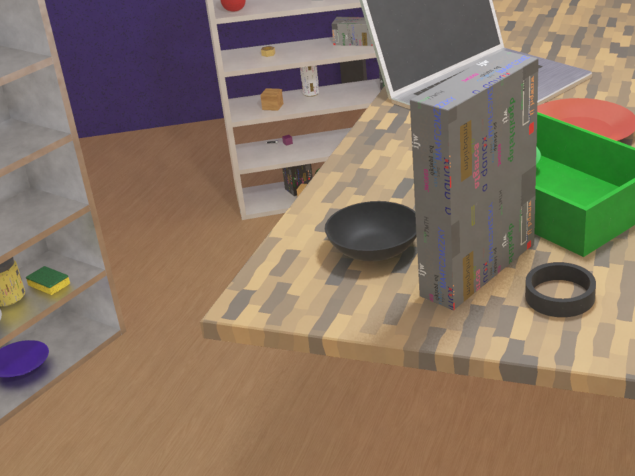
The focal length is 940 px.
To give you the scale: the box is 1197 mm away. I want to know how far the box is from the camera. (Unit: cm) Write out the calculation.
Depth: about 119.7 cm (your figure)
So the depth is 119.7 cm.
